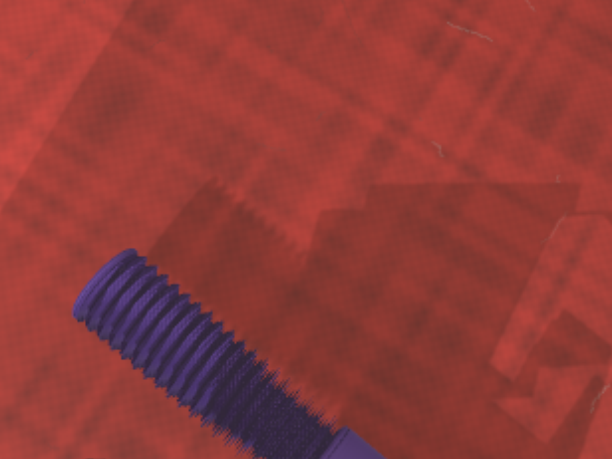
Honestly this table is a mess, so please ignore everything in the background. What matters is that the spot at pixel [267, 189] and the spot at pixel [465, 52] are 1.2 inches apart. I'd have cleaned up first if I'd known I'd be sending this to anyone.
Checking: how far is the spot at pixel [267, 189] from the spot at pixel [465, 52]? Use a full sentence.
The segment joining the spot at pixel [267, 189] and the spot at pixel [465, 52] has a length of 1.2 inches.
